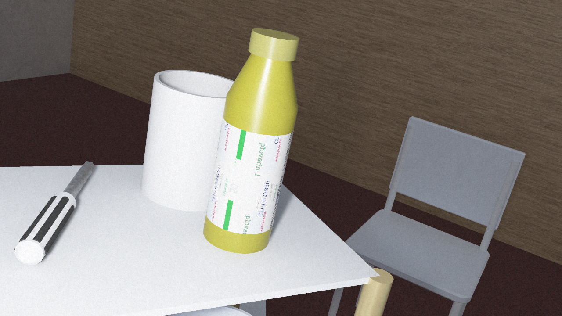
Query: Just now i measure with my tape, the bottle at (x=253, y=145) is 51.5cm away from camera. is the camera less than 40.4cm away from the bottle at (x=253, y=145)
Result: No.
